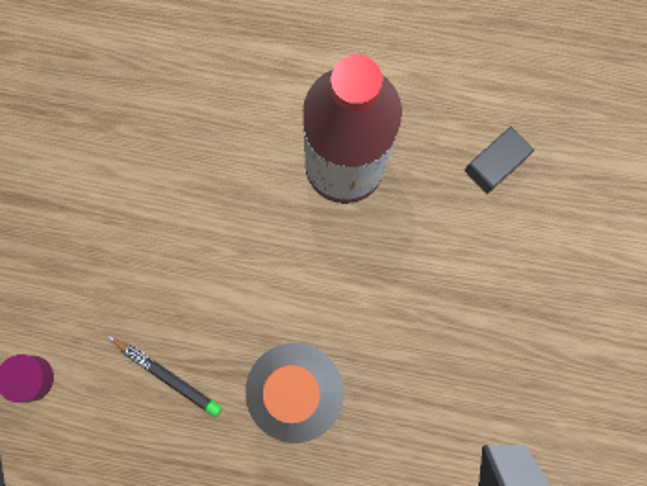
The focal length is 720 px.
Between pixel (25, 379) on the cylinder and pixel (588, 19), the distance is 0.541 meters.
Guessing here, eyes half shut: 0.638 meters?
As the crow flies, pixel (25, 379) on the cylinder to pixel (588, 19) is 0.541 meters.
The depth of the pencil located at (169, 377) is 0.553 meters.
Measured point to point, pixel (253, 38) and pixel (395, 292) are 0.247 meters apart.
